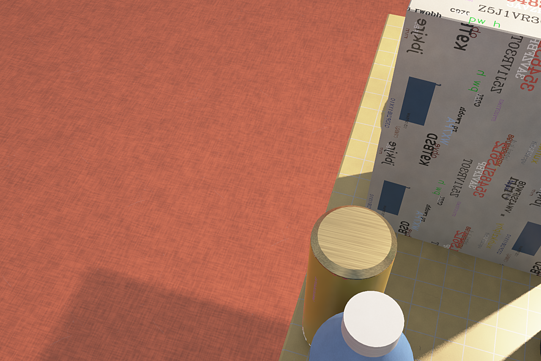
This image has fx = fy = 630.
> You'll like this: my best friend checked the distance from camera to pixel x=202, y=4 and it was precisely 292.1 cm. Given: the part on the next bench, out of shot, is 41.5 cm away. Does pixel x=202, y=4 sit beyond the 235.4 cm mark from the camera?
Yes.
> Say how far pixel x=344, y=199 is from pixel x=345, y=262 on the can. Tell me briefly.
27.3 cm
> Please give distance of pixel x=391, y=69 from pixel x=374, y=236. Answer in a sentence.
I get 45.8 cm.
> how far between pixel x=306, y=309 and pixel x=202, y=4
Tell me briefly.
251.4 cm
